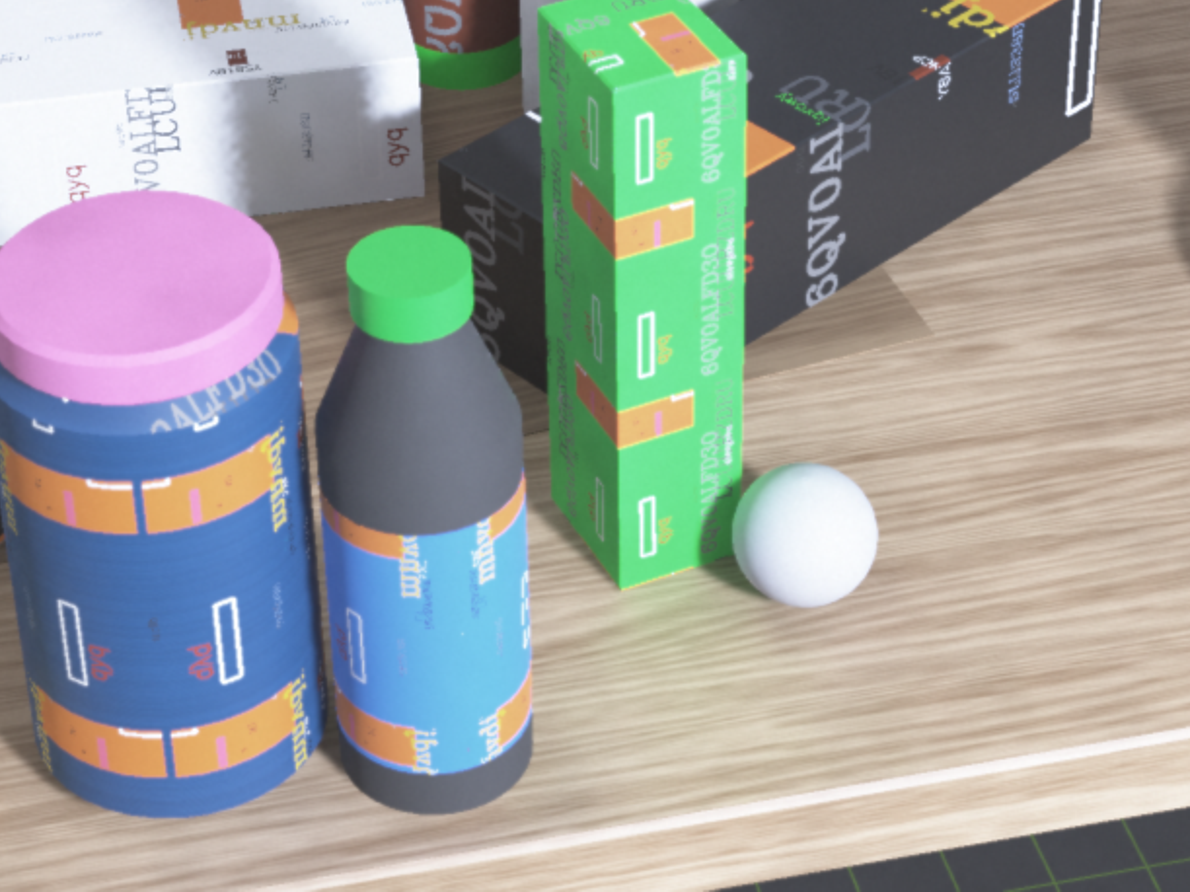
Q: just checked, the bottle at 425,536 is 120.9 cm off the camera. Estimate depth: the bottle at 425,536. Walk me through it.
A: Depth = 120.9 cm (as stated)
There's nothing to calculate: the depth is 120.9 cm.
